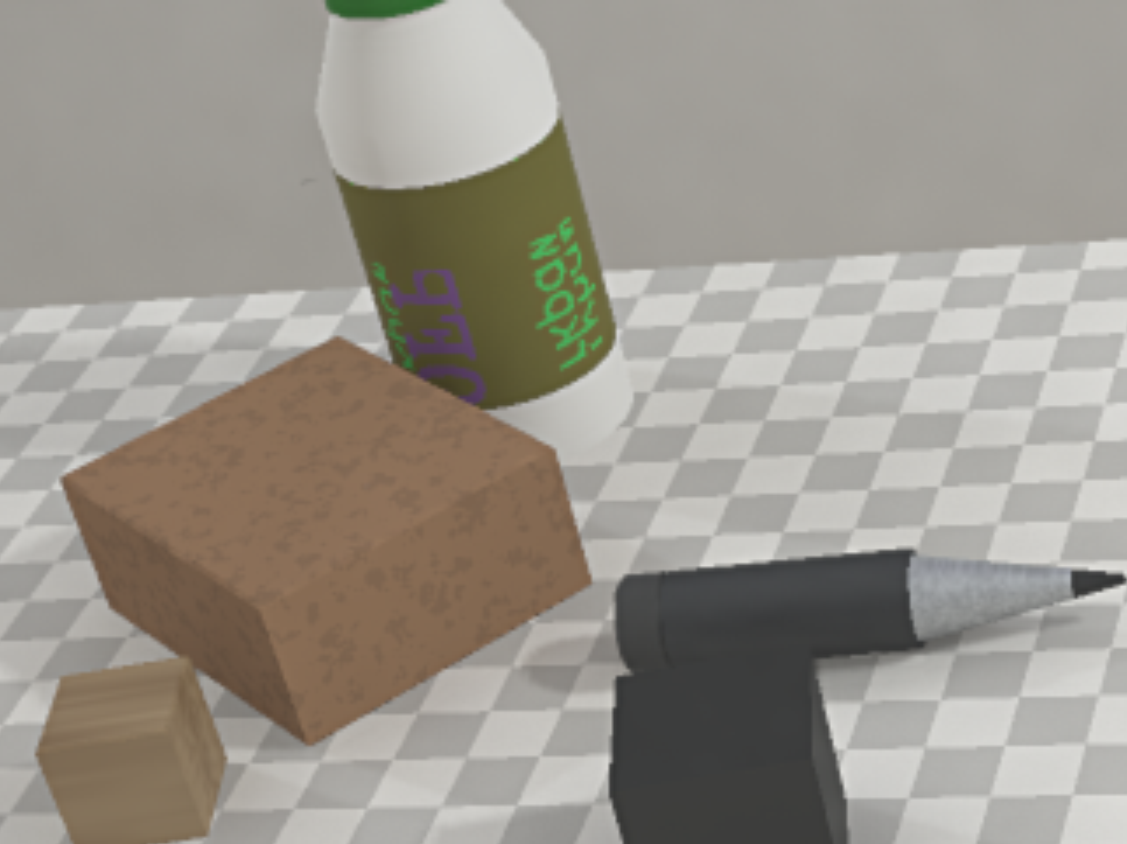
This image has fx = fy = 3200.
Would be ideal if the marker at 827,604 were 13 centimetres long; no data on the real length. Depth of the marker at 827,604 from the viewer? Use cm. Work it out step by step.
Real size ≈ 8.9 cm
Edges: (618, 625), (1123, 579)
Apparent size = √((1123 − 618)² + (625 − 579)²) = 507 px
Distance = focal length × real size ÷ apparent size = 3200 × 8.9 ÷ 507 = 56.2 cm
